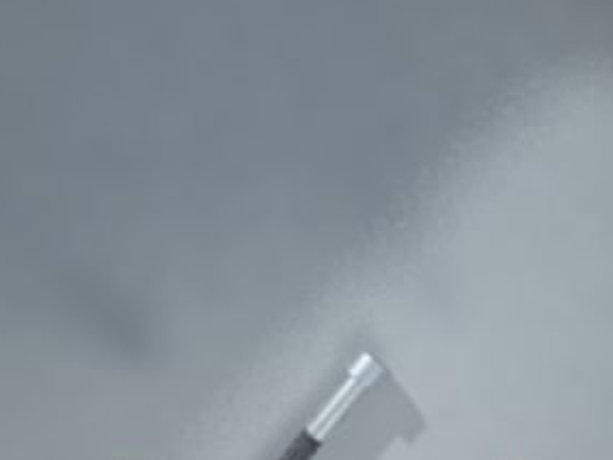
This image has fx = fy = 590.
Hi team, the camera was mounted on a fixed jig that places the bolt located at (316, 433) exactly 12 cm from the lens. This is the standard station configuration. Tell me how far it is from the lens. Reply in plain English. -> The depth is 12 cm.
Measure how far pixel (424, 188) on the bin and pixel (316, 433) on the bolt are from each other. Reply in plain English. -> It comes to 5.8 cm.
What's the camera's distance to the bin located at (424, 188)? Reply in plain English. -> 13.3 cm from the camera.
